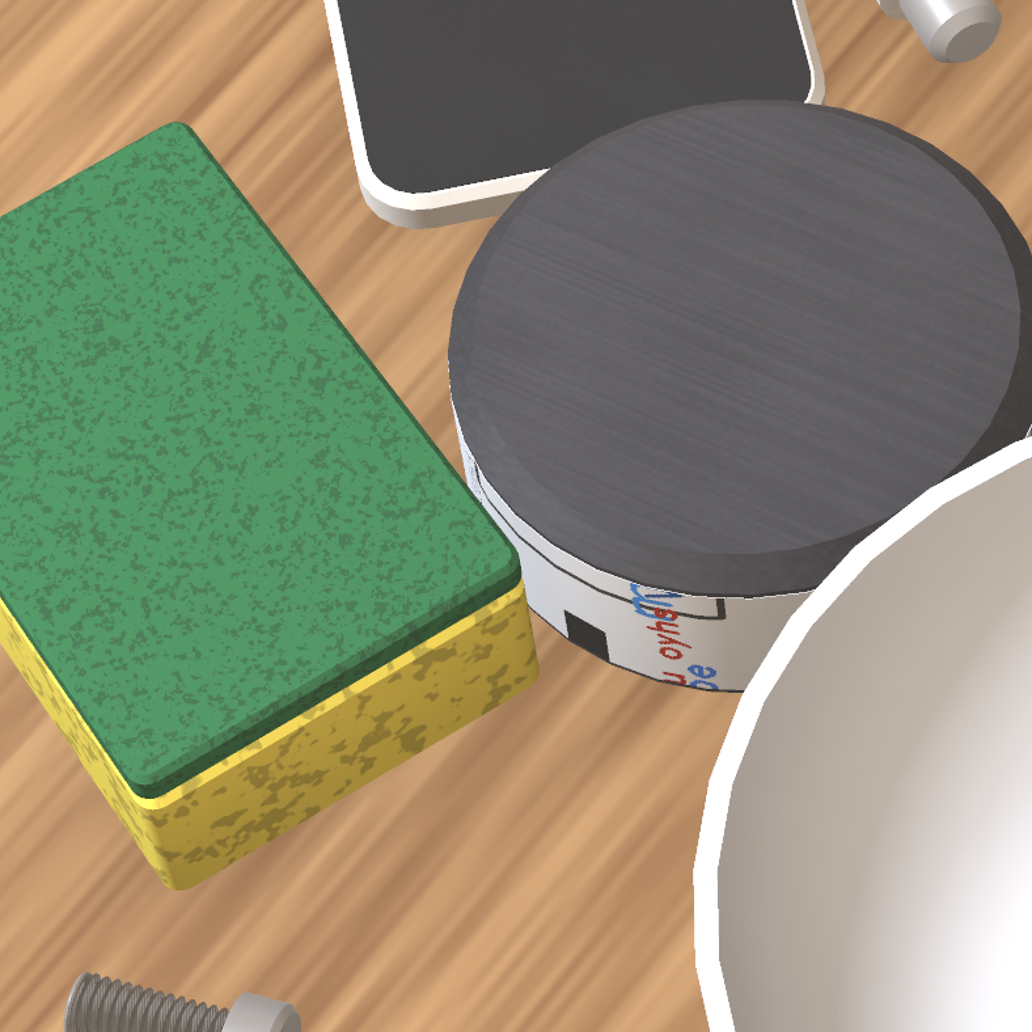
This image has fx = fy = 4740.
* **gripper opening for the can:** 0.085 m
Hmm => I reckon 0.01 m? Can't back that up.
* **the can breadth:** 0.085 m
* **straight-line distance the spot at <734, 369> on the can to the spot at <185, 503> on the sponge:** 0.079 m
